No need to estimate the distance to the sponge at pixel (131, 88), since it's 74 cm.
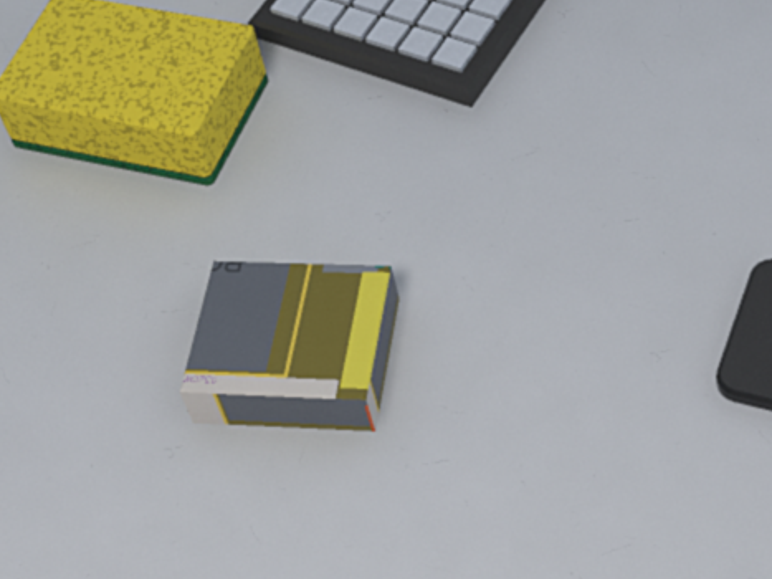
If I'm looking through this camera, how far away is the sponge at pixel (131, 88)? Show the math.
Distance from the camera ≈ 74.0 cm (your figure)
Answer: 74.0 cm
